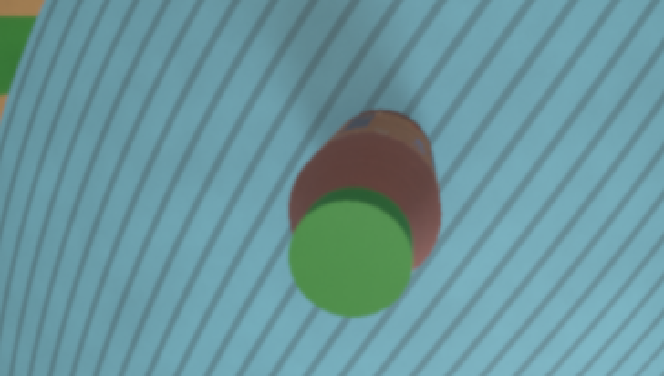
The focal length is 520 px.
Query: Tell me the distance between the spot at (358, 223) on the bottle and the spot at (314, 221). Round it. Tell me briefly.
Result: Just about 1cm.
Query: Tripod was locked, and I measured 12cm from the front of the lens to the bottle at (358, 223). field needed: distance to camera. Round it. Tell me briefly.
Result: The depth is 12cm.
